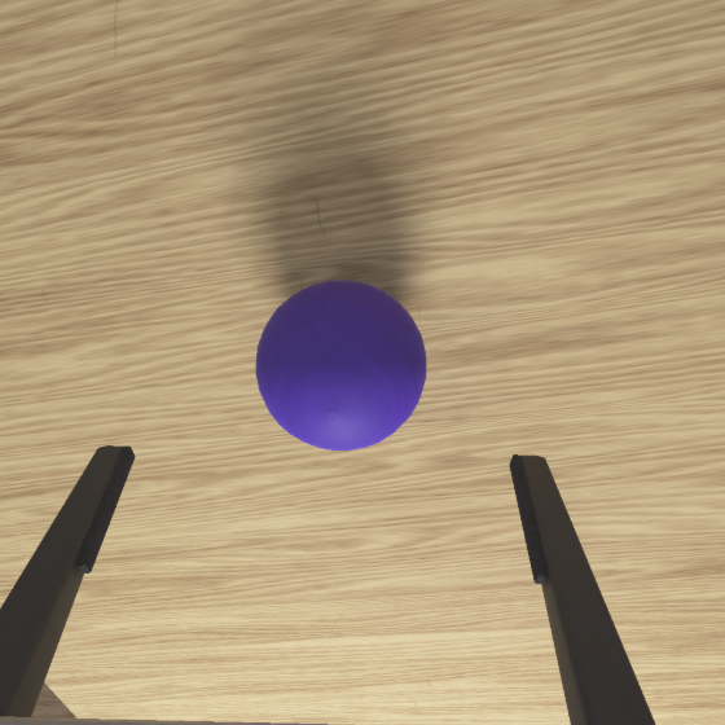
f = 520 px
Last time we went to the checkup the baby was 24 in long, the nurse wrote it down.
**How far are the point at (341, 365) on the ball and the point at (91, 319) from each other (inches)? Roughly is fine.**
5 in.

